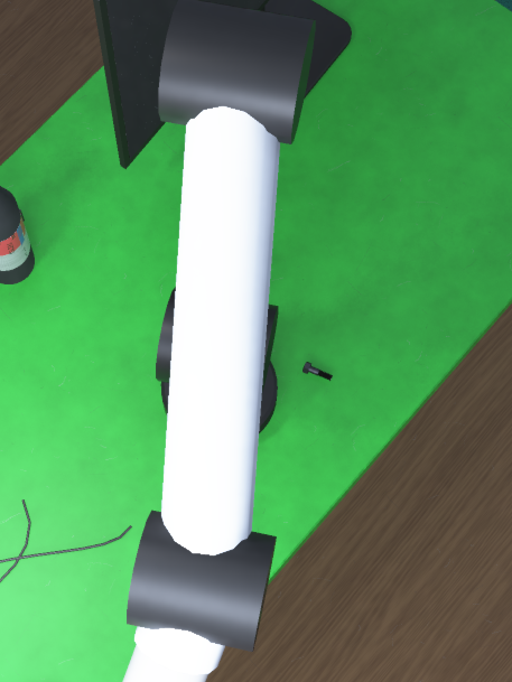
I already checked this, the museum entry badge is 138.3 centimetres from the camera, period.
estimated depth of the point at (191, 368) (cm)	110.8
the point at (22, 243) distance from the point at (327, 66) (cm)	46
